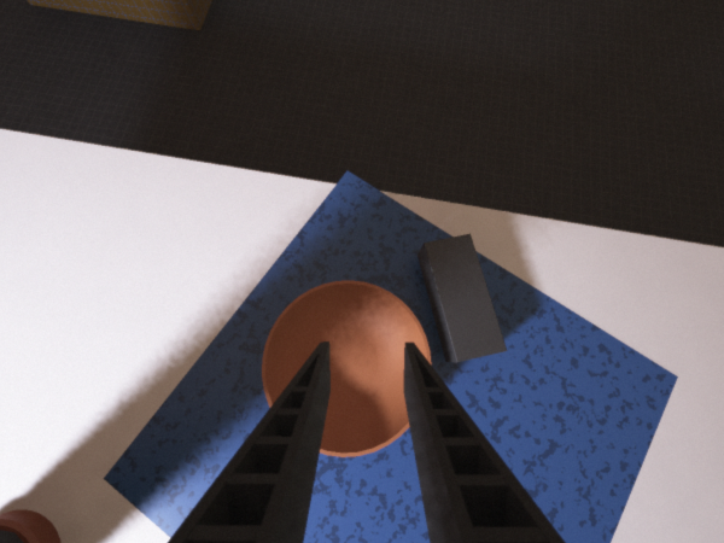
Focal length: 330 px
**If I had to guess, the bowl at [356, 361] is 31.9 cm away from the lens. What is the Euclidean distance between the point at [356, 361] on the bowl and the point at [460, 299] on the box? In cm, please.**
11.7

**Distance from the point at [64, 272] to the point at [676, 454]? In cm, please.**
63.6

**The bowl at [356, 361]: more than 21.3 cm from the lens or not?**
yep

